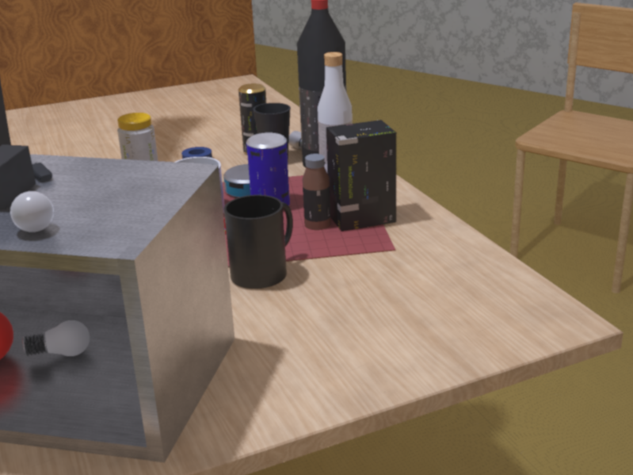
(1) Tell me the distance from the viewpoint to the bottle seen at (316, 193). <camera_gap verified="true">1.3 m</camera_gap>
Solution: 1.3 m
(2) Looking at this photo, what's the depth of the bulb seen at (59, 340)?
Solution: 0.994 m
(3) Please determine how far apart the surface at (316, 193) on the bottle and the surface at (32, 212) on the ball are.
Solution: 0.565 m
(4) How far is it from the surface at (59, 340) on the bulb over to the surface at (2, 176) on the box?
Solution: 0.221 m
